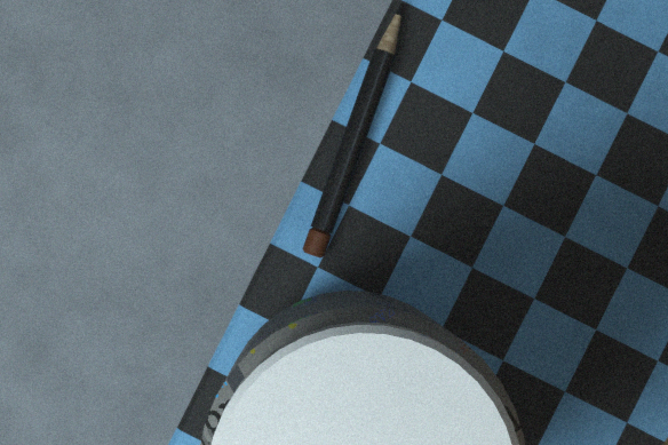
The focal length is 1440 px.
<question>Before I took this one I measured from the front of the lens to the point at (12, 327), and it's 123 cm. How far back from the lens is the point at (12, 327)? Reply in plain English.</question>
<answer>That's 123 cm.</answer>
